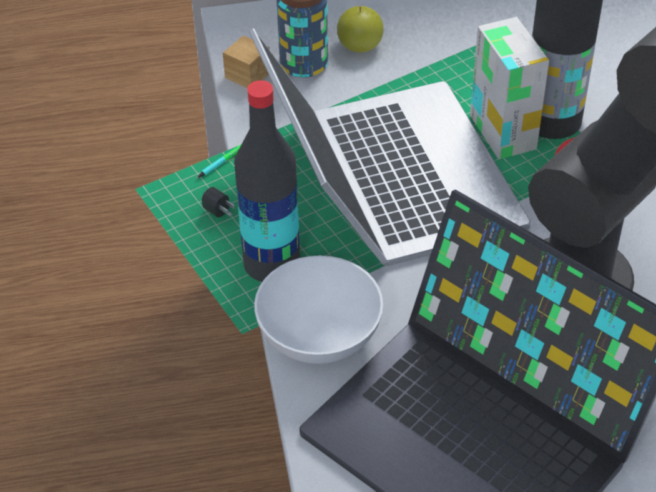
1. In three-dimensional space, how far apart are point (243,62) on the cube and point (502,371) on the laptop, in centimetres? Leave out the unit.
65
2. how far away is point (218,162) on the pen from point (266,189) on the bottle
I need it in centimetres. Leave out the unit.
29
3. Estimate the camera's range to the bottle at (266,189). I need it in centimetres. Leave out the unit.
161
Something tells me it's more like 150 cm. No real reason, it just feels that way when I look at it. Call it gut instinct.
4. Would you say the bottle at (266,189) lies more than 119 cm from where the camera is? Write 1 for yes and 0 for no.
1
